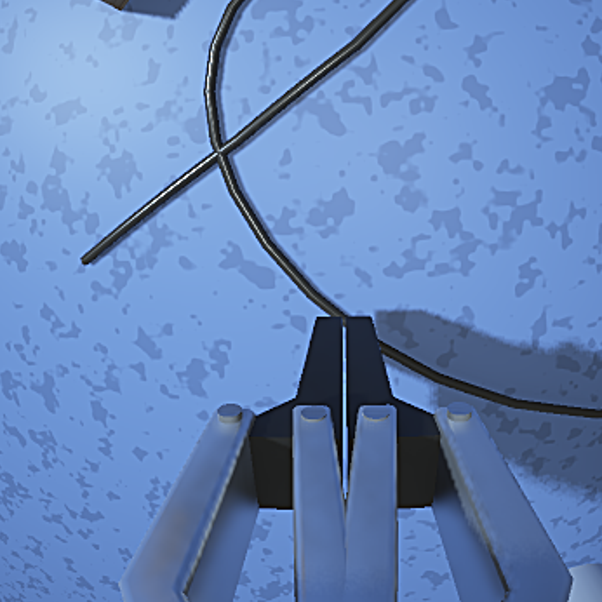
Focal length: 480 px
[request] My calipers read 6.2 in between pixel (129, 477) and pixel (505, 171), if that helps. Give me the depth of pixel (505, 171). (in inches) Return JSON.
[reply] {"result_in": 4.5}
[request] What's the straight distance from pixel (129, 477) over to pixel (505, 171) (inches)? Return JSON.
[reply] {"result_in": 6.2}
